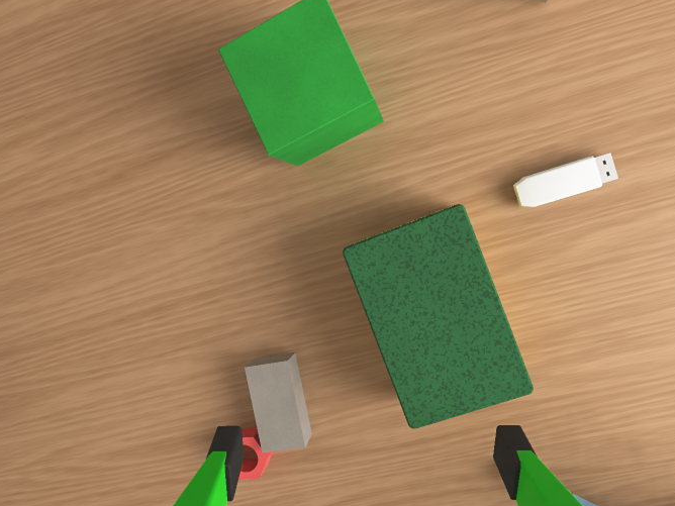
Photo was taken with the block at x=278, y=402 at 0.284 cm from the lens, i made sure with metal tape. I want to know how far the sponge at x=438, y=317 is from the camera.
roughly 0.241 metres
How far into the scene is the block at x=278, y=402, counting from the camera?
I think there's been a mix-up: it looks like 0.284 metres, not 0.284 cm.
